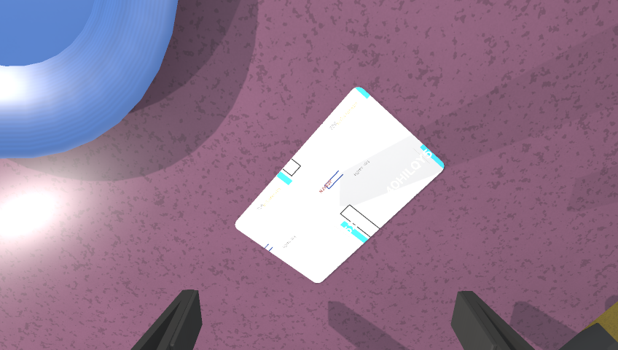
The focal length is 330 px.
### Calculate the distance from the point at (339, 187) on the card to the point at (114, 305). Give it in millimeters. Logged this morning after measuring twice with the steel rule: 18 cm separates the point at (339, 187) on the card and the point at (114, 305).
180

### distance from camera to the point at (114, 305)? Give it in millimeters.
231

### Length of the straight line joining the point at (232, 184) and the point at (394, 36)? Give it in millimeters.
119

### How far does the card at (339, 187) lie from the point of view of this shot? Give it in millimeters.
194

